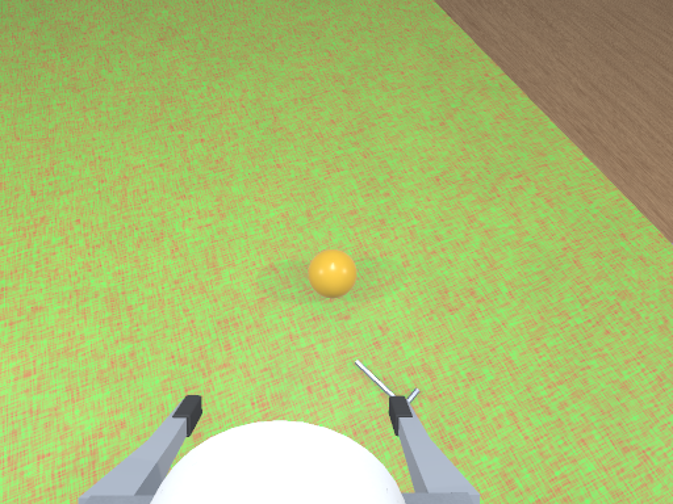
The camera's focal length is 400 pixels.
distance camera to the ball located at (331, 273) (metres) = 0.437
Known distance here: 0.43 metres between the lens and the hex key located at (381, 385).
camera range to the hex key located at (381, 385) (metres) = 0.43
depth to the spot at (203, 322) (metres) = 0.464
